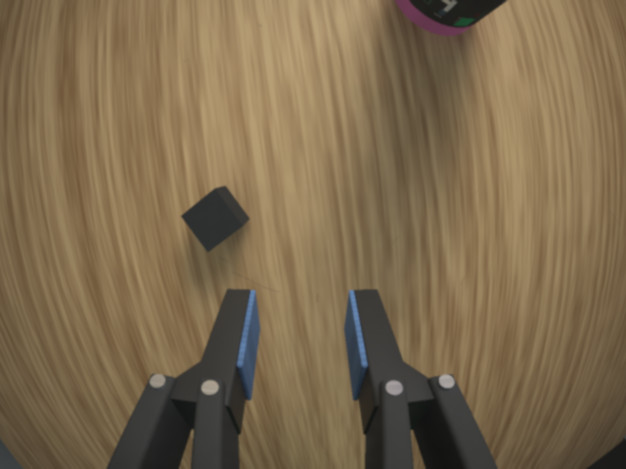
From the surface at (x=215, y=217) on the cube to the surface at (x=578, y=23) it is 0.34 m.
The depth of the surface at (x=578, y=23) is 0.16 m.
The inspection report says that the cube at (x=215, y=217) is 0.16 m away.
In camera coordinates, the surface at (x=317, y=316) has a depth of 0.2 m.
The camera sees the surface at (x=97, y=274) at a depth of 0.19 m.
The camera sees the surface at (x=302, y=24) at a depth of 0.16 m.
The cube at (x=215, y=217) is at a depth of 0.16 m.
